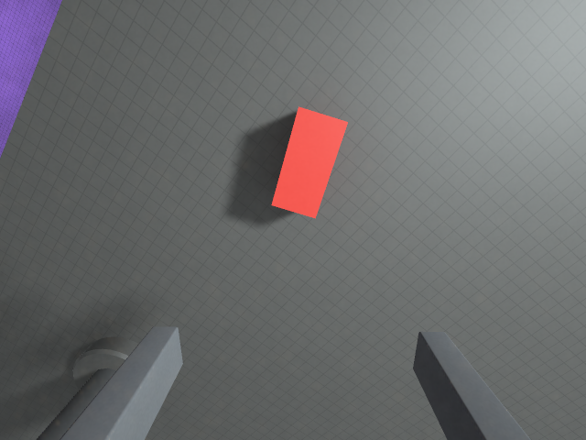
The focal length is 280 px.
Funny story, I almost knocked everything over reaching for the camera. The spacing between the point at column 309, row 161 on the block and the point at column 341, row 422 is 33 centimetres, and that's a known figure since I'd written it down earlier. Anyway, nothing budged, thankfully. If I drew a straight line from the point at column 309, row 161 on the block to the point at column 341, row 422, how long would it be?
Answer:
33 centimetres.
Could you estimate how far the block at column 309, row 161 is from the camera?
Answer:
20.7 centimetres.
